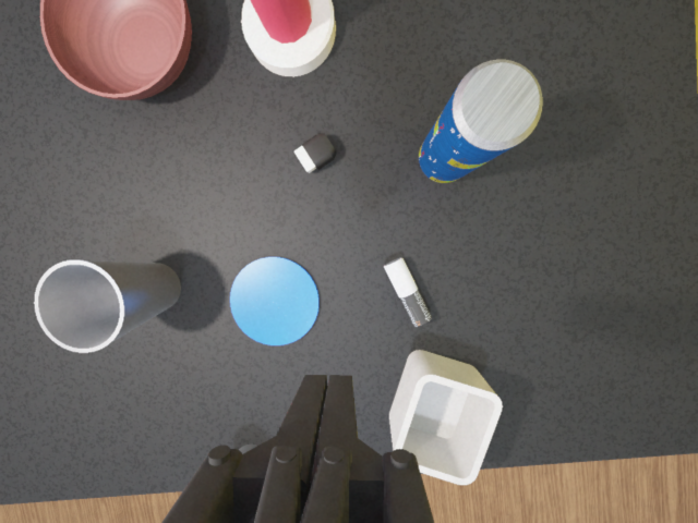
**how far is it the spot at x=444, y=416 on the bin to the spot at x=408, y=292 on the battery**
About 0.149 m.

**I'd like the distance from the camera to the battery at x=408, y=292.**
About 0.31 m.

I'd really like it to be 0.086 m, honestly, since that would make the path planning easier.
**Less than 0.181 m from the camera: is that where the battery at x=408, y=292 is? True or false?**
False.

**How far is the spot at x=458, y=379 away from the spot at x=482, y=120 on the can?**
About 0.218 m.

